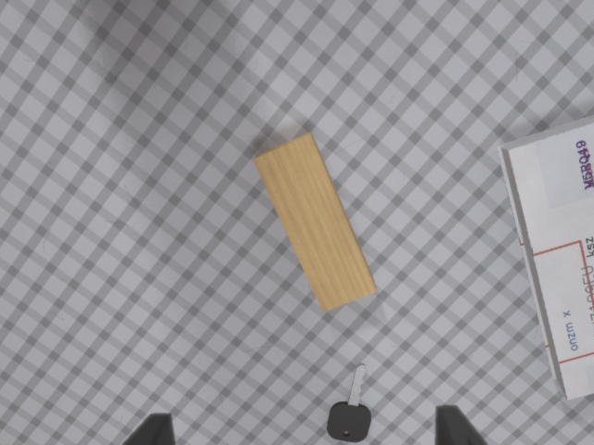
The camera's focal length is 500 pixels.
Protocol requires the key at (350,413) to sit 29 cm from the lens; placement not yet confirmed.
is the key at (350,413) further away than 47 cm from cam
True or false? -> false
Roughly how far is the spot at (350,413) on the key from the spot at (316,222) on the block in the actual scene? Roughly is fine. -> 13 cm
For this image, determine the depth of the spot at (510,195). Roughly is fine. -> 28 cm
